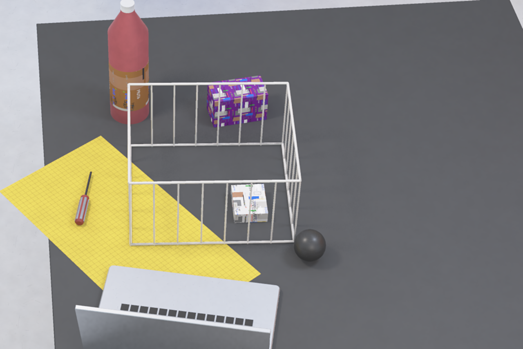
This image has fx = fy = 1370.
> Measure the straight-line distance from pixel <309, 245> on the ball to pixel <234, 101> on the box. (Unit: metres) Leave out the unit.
0.44
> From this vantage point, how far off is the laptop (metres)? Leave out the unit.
2.72
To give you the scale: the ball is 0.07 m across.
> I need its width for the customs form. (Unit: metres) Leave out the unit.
0.07
